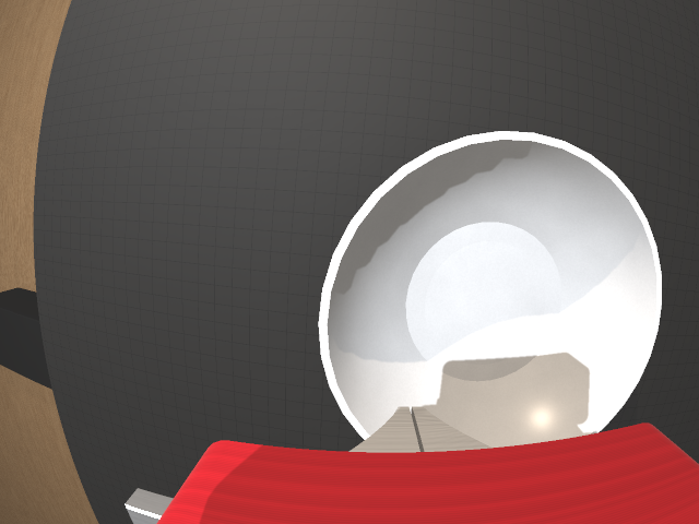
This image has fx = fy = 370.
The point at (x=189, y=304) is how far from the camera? 170mm.
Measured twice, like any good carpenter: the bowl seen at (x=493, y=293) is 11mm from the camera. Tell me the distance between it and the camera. I think there's been a mix-up: it looks like 154mm, not 11mm.
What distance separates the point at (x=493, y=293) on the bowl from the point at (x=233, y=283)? 119mm.
